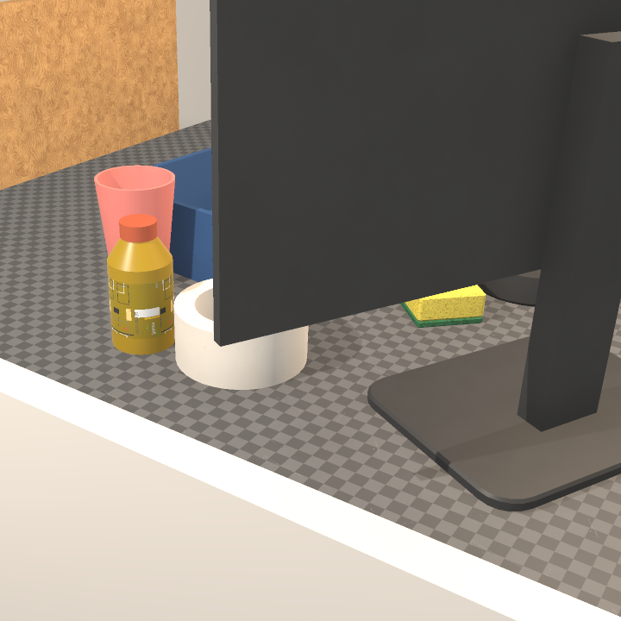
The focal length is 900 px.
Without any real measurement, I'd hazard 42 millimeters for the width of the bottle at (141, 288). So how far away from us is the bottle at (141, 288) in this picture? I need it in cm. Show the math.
True size ≈ 5.1 cm
Edge pixels: (108, 285), (172, 283)
Apparent size = √((172 - 108)² + (285 - 283)²) = 64 px
Depth = focal length × true size / apparent size = 900 × 5.1 / 64 = 71.7 cm
